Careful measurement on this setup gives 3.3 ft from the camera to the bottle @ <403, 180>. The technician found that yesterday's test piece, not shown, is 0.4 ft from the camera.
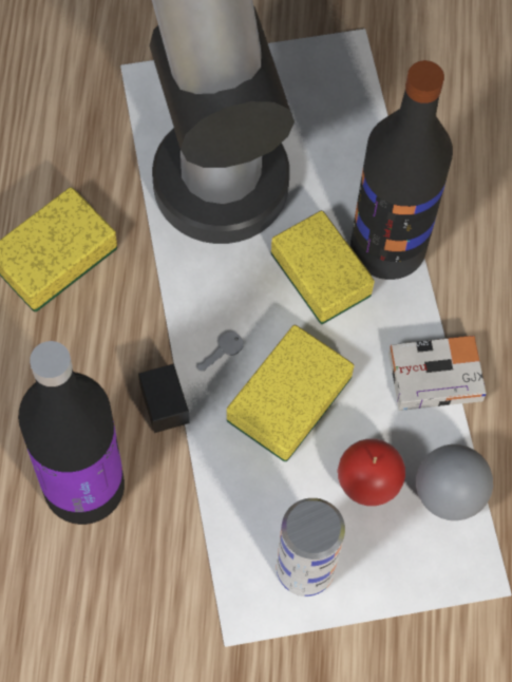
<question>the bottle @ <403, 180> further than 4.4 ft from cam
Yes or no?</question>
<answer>no</answer>
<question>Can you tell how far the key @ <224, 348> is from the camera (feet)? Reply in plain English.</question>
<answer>The distance from the camera to the key @ <224, 348> is 3.6 ft.</answer>
